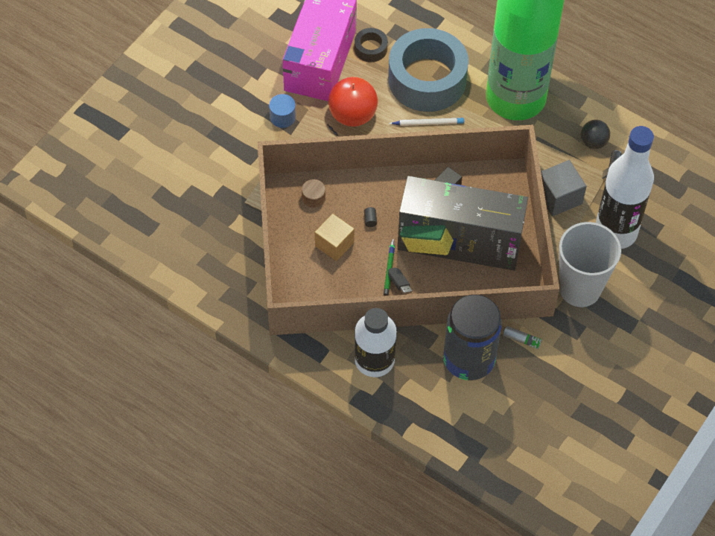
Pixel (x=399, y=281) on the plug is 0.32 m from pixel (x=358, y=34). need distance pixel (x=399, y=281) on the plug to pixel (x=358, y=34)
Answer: I get 0.32 m.
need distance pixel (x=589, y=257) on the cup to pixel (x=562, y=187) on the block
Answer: It comes to 0.08 m.
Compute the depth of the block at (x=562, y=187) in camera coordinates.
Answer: Depth: 1.75 m.
